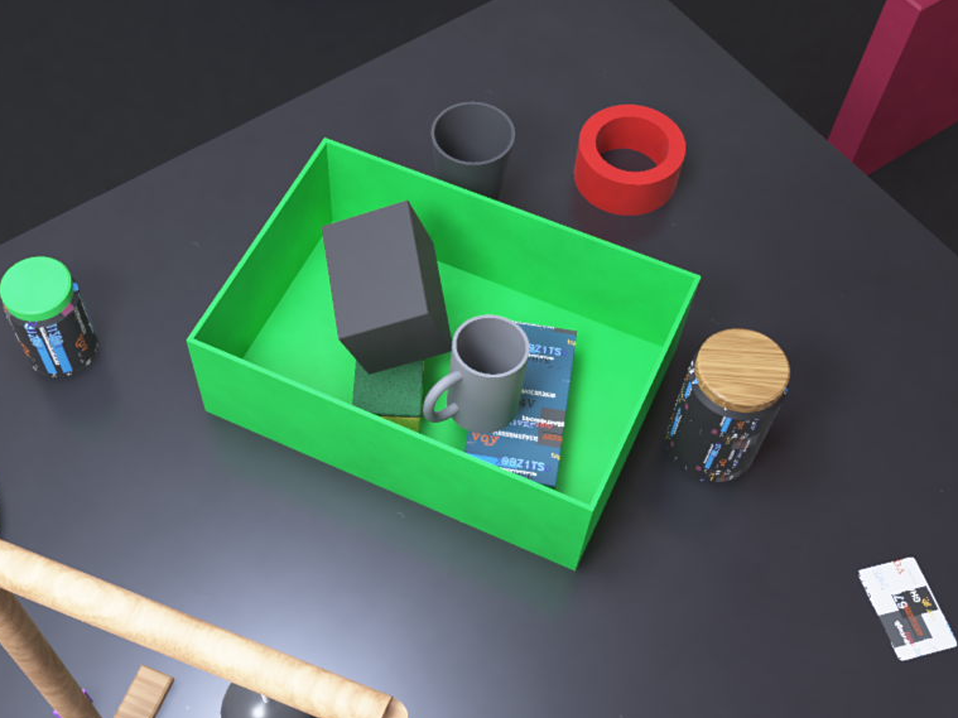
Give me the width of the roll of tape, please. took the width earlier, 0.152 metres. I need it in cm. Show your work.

True size ~ 15.2 cm (given)
So the width is 15.2 cm.
